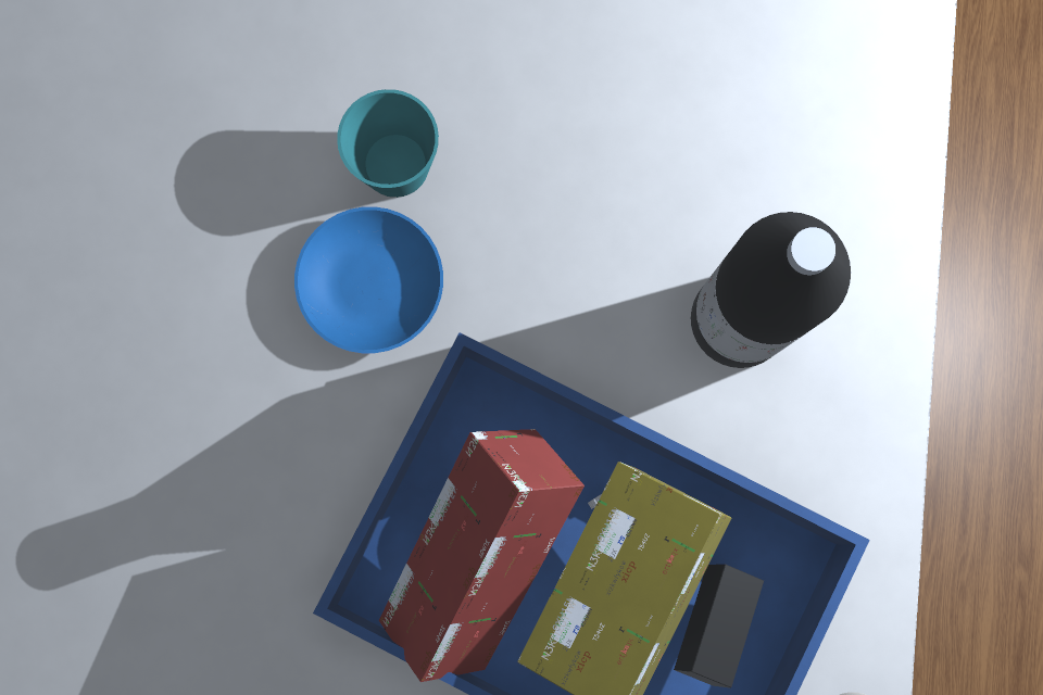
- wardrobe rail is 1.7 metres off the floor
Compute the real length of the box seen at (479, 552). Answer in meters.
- 0.22 metres.
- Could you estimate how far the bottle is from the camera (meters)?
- Approximately 1.011 metres.
